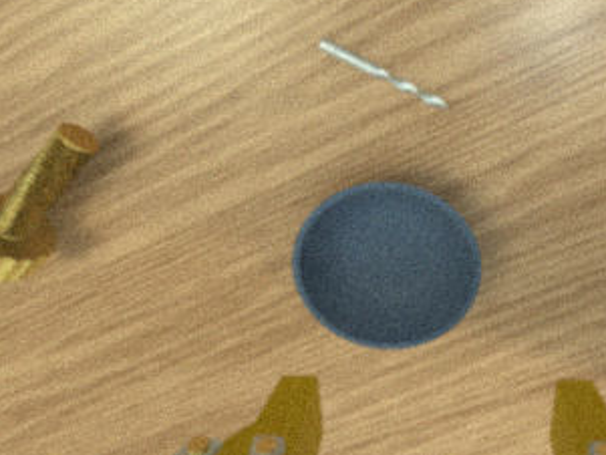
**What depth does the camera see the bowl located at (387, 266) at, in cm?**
24.8 cm

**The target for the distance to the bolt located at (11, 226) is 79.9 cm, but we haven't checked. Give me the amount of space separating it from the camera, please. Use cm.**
25.7 cm

